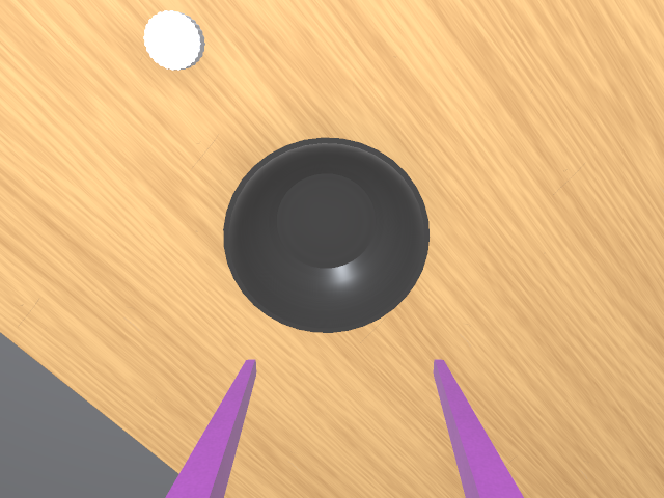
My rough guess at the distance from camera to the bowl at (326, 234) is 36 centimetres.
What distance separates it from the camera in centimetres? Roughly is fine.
33 centimetres
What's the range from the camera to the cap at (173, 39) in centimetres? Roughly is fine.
29 centimetres
